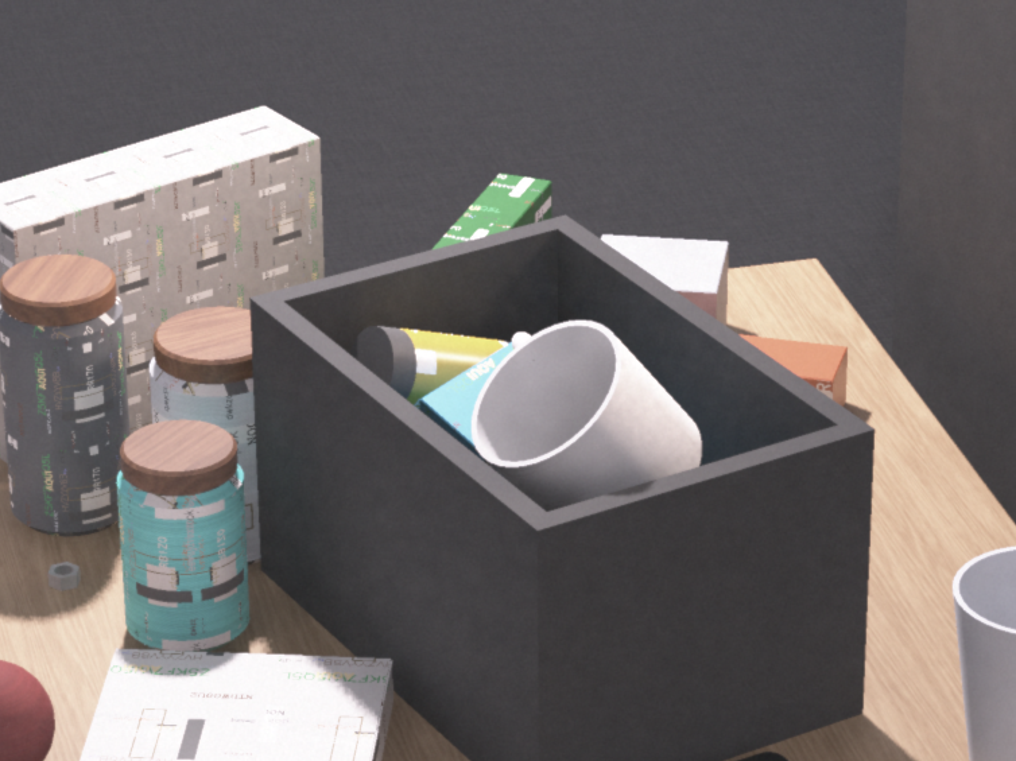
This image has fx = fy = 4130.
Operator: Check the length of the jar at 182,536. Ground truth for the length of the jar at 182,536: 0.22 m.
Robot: 0.22 m
